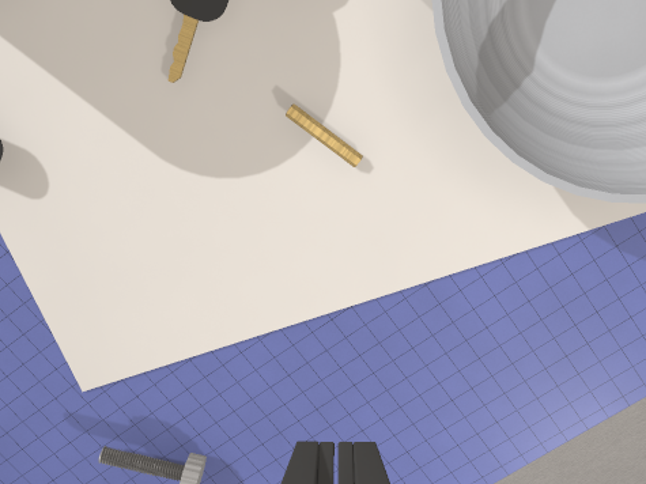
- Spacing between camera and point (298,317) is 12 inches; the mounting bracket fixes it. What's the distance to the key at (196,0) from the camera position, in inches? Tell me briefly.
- Depth: 10.3 inches.
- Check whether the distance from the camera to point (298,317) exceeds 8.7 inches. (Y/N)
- Y
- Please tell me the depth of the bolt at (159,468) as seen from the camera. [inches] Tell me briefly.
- 12.6 inches from the camera.
